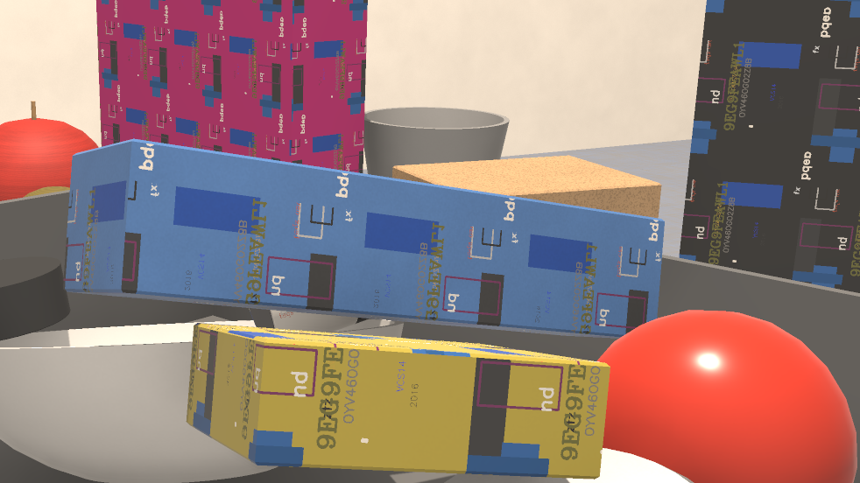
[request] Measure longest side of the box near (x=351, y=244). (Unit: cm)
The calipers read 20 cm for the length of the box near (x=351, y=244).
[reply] 20 cm.
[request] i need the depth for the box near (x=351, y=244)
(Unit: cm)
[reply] 39.7 cm.
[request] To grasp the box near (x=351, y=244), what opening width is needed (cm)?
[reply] 4.2 cm.
